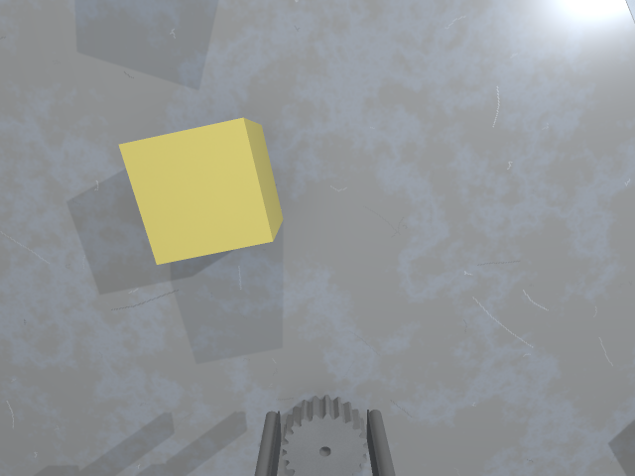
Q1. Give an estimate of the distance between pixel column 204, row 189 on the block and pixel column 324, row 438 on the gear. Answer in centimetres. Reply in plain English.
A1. Approximately 14.7 centimeters.

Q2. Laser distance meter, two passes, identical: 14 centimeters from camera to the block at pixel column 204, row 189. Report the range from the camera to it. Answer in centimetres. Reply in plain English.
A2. The depth is 14 centimeters.

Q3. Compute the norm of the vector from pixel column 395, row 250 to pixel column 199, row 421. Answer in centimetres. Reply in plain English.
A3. I get 14.7 centimeters.

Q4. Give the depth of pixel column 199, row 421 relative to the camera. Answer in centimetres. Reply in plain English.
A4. The camera is 21.7 centimeters from pixel column 199, row 421.

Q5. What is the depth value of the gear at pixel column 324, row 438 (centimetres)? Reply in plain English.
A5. 20.1 centimeters.

